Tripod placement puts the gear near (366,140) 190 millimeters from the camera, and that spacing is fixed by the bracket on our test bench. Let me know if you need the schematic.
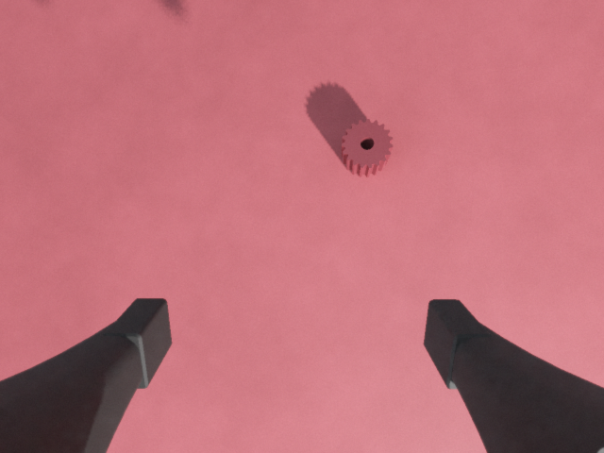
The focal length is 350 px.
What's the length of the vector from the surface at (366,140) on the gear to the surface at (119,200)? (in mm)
154 millimeters
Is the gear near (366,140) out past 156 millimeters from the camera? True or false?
true
